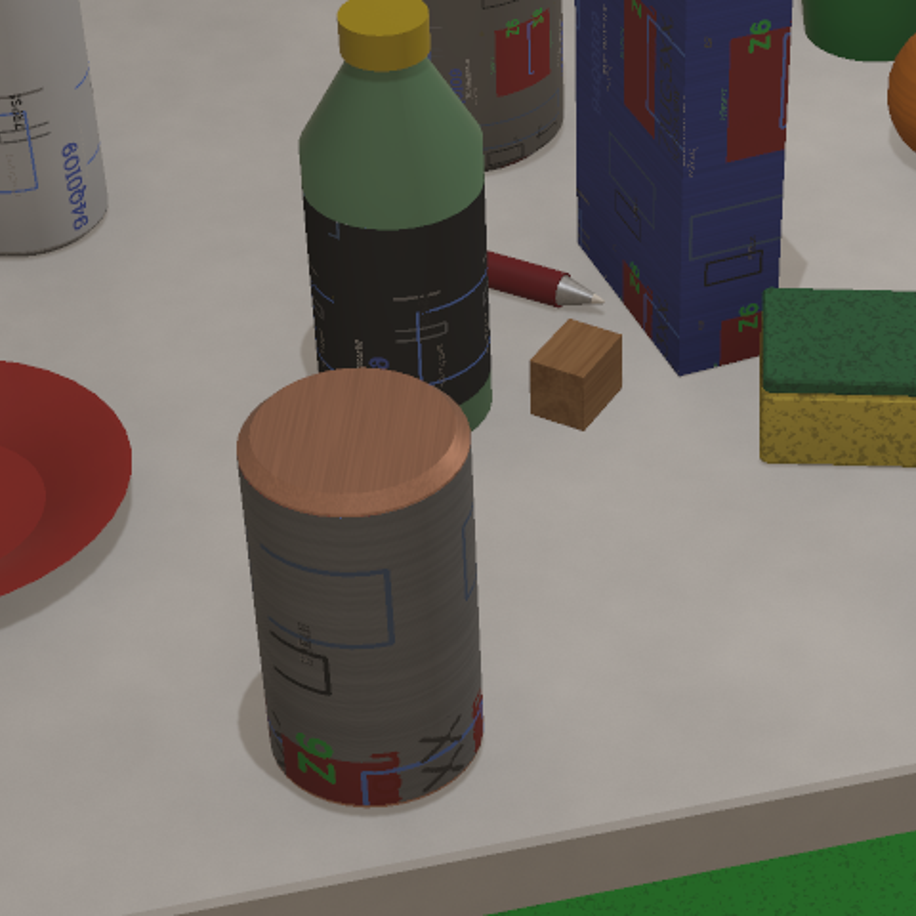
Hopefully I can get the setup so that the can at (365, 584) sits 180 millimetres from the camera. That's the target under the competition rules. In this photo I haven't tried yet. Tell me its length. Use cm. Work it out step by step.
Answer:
Depth ~ 74.1 cm
Edges: (350, 368), (369, 805)
Size in the image = sqrt((369 - 350)**2 + (805 - 368)**2) = 437 px
Focal length ~ 2530 px
Actual size = depth * size in the image / focal length = 74.1 * 437 / 2530 = 12.8 cm
